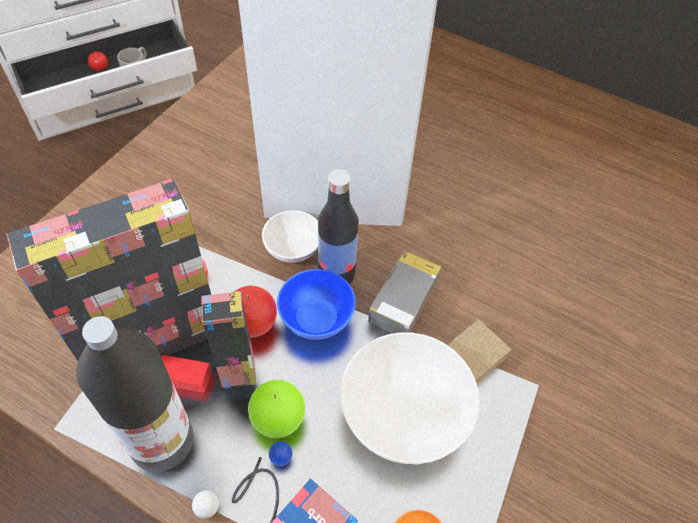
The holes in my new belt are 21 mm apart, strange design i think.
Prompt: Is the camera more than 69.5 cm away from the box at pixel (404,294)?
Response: Yep.

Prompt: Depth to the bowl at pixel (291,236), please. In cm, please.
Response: 111.6

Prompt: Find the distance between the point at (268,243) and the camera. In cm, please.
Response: 108.8

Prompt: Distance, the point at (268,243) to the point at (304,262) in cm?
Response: 6.7

